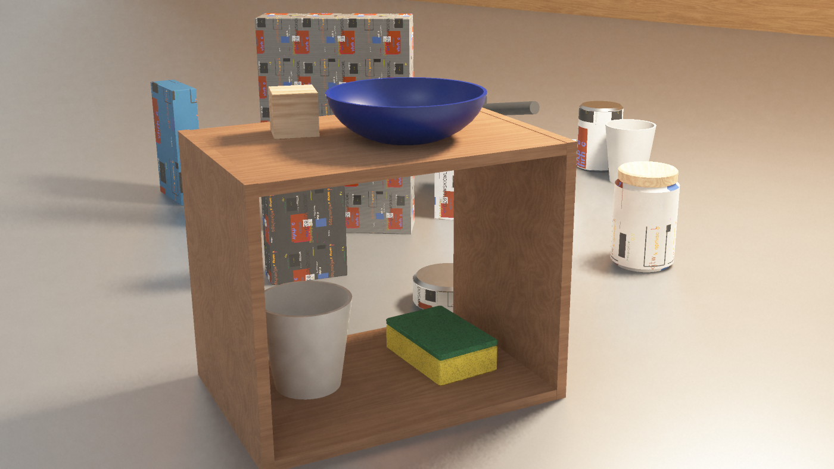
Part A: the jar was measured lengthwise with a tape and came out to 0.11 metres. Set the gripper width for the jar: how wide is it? 0.06 metres
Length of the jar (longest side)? 0.11 metres
